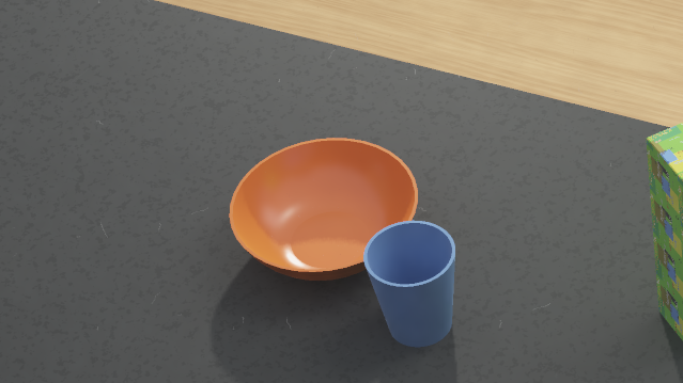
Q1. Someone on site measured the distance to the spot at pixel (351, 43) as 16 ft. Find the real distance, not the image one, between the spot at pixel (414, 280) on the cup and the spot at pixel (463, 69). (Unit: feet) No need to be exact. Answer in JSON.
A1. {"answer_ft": 6}

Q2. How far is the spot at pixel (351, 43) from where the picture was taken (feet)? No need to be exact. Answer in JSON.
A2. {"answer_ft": 16}

